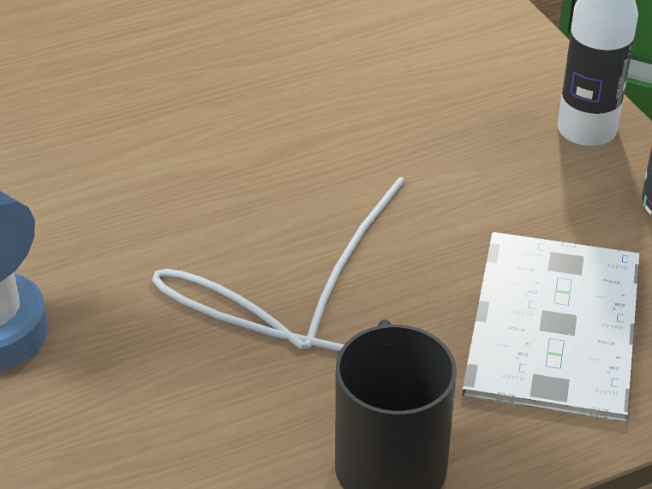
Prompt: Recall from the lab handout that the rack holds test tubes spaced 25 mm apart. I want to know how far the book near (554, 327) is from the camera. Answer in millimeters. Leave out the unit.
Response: 1189

